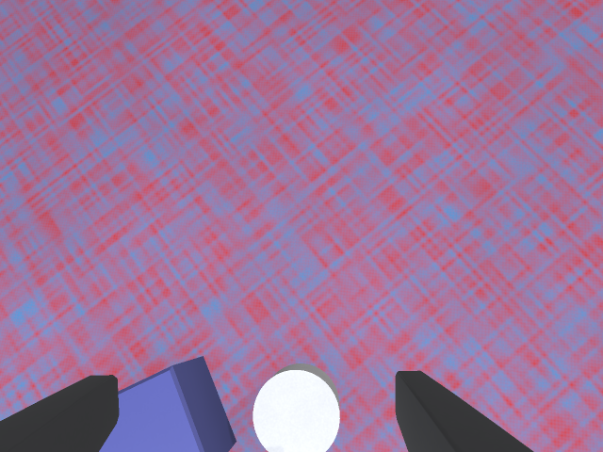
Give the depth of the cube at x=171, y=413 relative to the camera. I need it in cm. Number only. 13.6
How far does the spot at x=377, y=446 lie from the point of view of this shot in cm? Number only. 16.2
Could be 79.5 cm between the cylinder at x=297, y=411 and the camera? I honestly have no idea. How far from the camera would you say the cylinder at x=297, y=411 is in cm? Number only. 14.7
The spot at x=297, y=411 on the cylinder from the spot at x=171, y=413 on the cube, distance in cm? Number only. 4.2
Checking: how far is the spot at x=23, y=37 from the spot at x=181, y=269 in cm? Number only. 14.8
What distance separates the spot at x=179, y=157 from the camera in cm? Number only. 19.3
